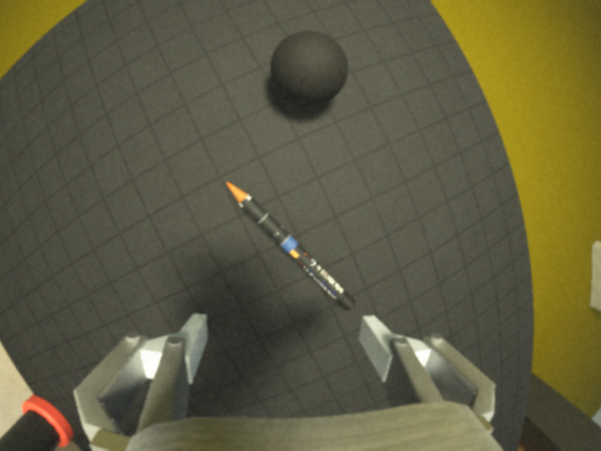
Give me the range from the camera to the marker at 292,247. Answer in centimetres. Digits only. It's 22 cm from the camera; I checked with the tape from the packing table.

22

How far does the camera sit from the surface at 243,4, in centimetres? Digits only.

20

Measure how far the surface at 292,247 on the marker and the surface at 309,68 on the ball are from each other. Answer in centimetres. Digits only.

13.2

